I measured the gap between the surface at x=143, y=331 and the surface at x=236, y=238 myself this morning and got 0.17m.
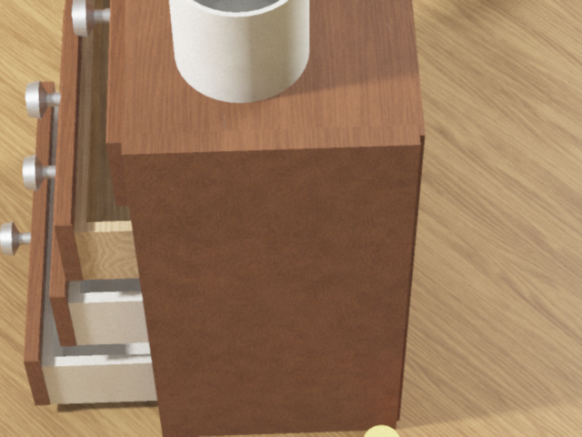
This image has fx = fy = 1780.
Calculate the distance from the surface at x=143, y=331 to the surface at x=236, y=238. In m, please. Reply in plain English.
It comes to 0.17m.

